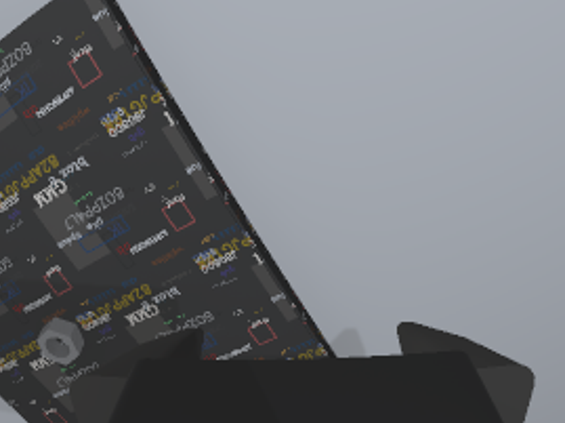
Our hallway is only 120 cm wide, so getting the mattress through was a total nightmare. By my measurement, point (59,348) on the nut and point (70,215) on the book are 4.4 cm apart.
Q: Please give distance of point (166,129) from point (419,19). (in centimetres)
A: 6.6 cm.
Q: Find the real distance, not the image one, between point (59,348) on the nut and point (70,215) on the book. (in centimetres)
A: 4.4 cm.
